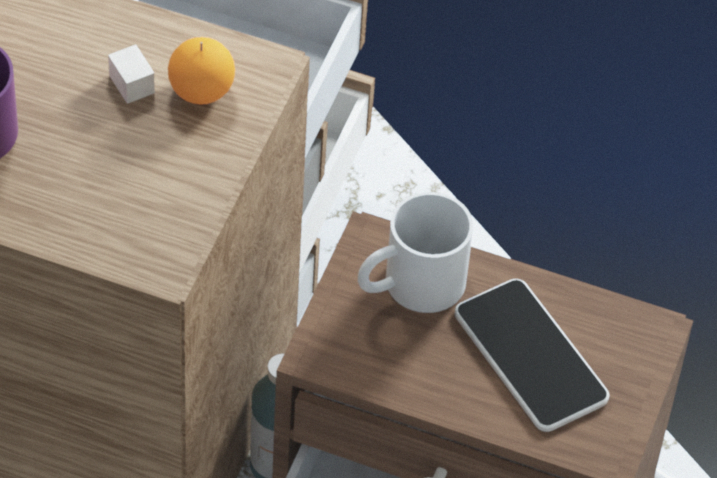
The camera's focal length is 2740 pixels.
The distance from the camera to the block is 2.5 meters.
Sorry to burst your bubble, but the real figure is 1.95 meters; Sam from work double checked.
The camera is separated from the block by 1.95 meters.
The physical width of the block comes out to 0.03 meters.
